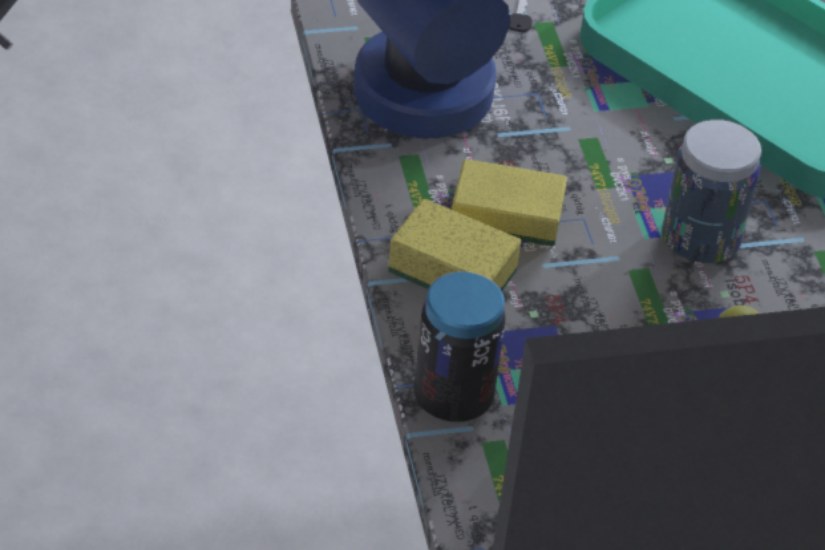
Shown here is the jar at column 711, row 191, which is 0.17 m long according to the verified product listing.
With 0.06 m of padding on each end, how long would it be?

0.29 m

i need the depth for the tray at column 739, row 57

2.74 m

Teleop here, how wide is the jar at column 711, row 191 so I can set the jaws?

0.09 m

